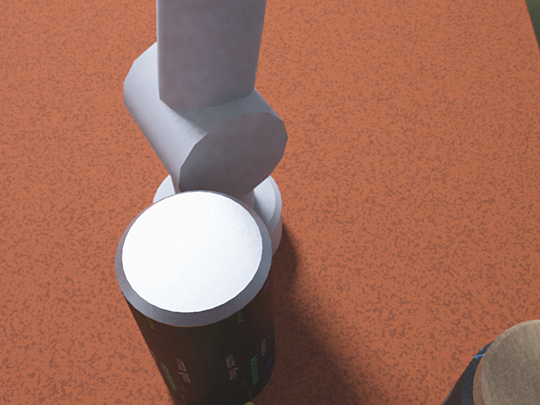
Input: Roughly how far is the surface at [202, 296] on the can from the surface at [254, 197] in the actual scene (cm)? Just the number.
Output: 14.3
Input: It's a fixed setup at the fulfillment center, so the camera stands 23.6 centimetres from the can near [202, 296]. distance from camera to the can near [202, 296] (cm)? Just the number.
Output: 23.6
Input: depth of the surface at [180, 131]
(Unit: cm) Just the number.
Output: 27.6
